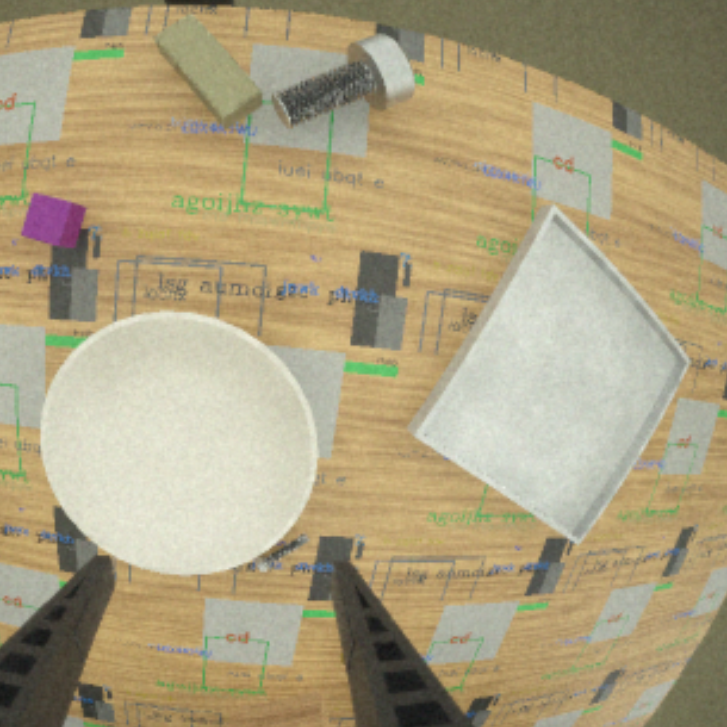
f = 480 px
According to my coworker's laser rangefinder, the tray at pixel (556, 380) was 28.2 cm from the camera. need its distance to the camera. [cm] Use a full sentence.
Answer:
Along the camera's viewing axis, the tray at pixel (556, 380) is 28.2cm out.
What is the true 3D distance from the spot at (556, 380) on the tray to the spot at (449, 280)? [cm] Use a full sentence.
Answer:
A straight line from the spot at (556, 380) on the tray to the spot at (449, 280) would be 9.4cm long.
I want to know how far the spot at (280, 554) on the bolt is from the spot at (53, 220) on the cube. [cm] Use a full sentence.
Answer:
The segment joining the spot at (280, 554) on the bolt and the spot at (53, 220) on the cube has a length of 22.1cm.
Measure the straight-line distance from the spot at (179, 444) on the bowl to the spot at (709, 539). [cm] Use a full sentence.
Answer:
In the real scene, the spot at (179, 444) on the bowl and the spot at (709, 539) are separated by 47.9cm, point to point.
